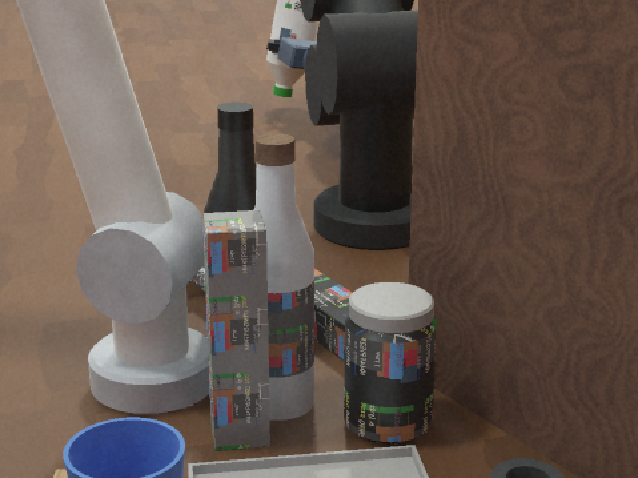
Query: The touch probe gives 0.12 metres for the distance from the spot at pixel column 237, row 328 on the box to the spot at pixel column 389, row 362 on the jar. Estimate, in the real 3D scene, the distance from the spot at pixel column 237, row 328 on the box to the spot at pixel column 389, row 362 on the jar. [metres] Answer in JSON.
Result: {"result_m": 0.12}
